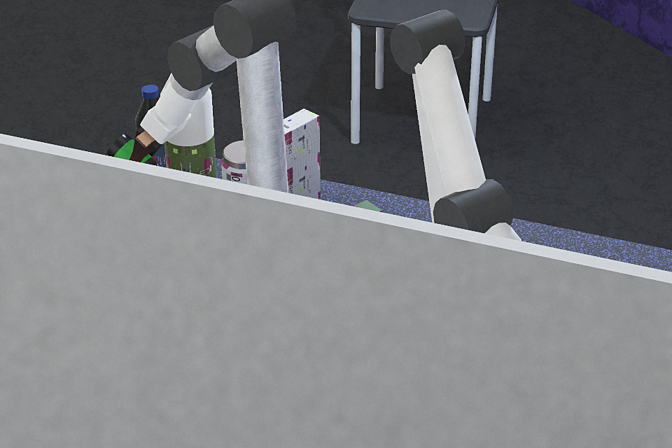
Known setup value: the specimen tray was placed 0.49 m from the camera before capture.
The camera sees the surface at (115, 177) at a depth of 1.6 m.
